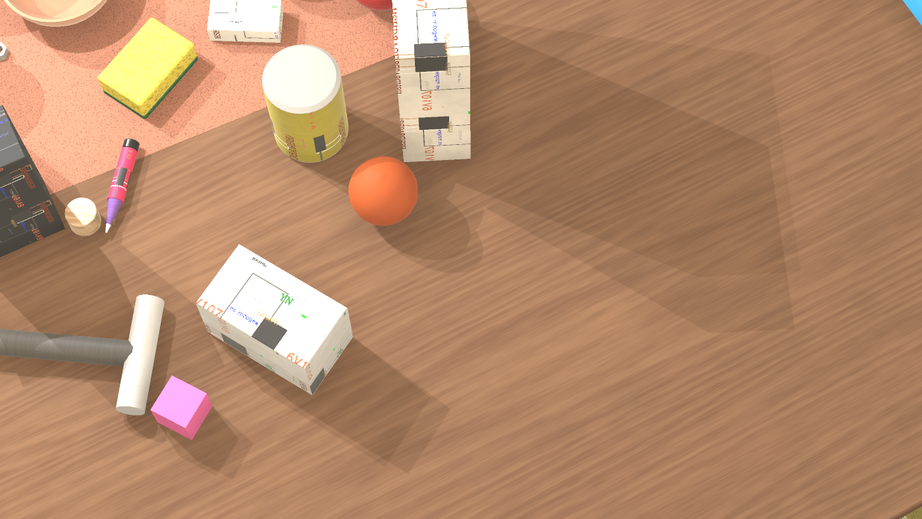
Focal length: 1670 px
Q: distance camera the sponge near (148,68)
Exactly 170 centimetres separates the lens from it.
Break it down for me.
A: Distance from the camera = 170.0 cm, as given
Answer: 170.0 cm
